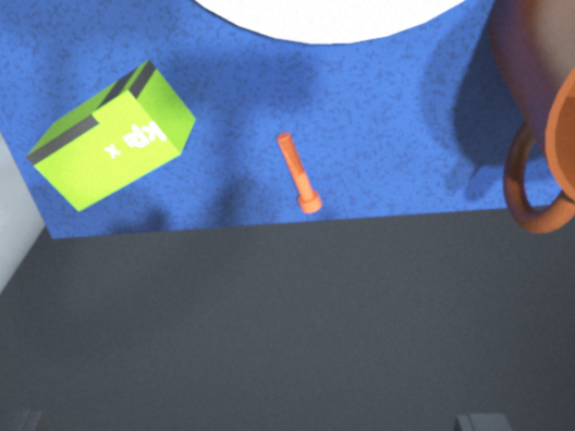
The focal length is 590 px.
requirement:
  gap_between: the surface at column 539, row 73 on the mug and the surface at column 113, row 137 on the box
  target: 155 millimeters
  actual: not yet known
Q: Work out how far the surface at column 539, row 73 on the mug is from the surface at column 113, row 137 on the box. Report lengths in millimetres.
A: Roughly 194 mm.
